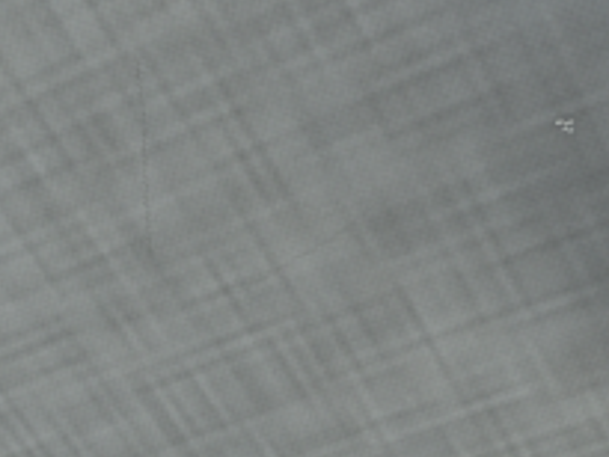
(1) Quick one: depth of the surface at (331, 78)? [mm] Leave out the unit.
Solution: 150
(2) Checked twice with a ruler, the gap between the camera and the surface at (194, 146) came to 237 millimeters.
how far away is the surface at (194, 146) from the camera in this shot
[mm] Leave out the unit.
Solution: 237
